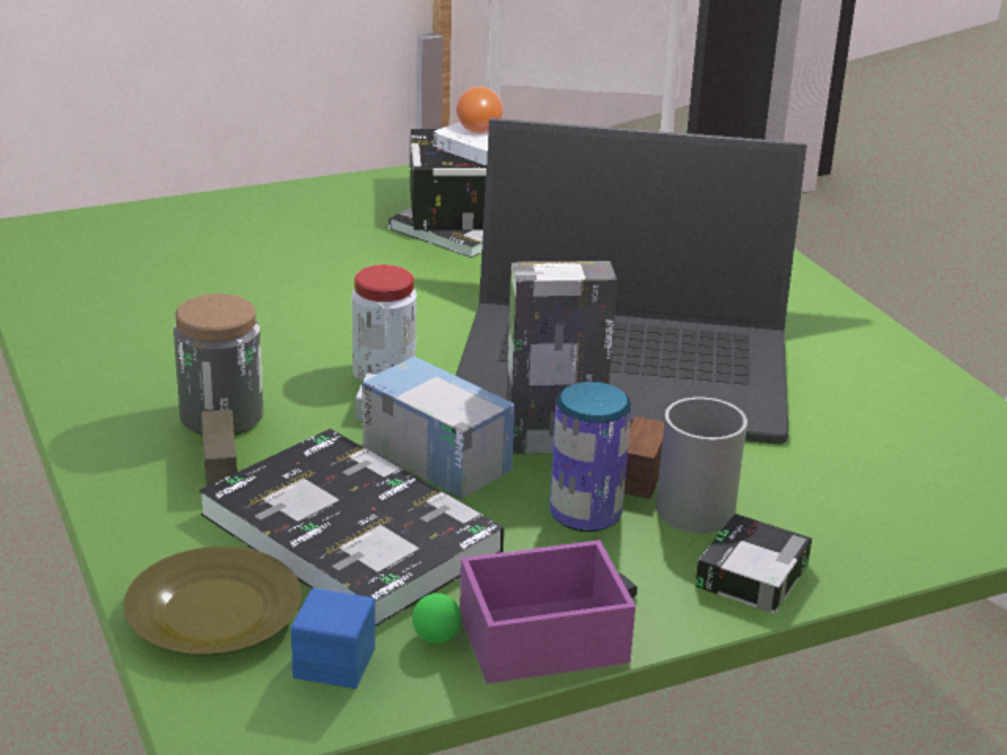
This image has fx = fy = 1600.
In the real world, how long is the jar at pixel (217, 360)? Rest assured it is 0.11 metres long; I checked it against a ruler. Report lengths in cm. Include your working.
Actual size = 11.0 cm (your figure)
There's nothing to calculate: the length is 11.0 cm.
